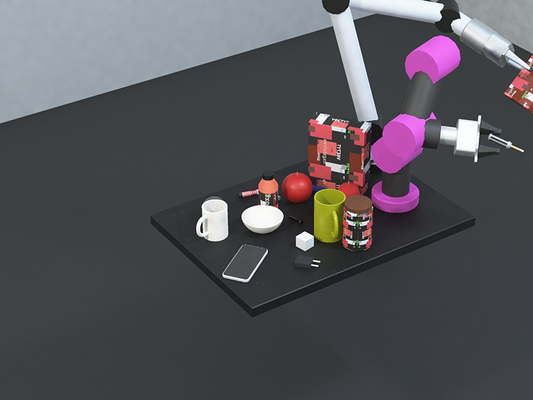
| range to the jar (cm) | 321 |
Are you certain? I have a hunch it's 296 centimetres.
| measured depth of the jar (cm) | 321 |
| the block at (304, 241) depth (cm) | 325 |
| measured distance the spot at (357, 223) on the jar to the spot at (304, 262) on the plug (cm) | 16 |
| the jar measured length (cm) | 14 |
